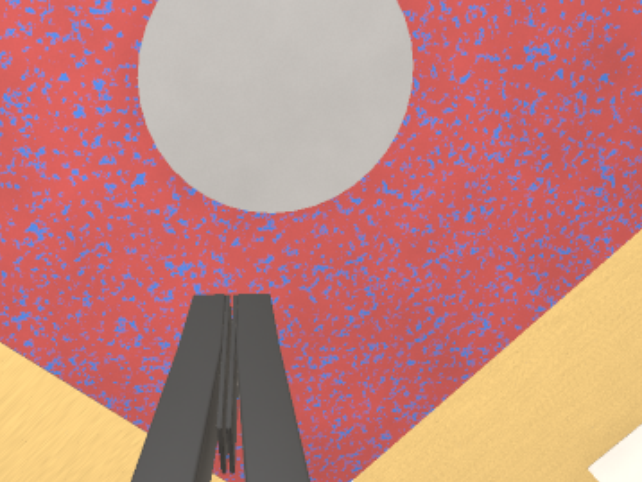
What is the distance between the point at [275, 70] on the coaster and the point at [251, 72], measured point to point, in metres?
0.008 m.
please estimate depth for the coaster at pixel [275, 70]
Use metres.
0.203 m.
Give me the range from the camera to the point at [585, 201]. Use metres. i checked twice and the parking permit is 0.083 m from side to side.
0.267 m.
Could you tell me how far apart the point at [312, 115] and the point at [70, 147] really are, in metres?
0.087 m.
